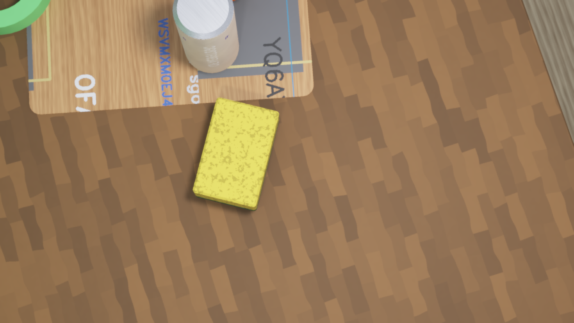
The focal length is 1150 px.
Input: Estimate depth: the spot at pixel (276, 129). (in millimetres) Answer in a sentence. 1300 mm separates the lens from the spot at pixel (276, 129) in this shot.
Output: That's 1300 mm.
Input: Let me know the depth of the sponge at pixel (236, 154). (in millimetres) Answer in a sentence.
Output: It's 1255 mm away.
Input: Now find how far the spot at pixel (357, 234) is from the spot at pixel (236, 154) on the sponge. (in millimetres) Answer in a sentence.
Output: It comes to 163 mm.
